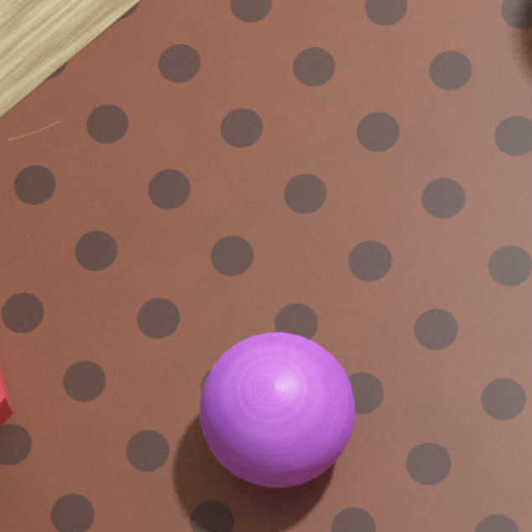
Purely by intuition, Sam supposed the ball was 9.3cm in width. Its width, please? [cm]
5.6
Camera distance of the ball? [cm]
117.5
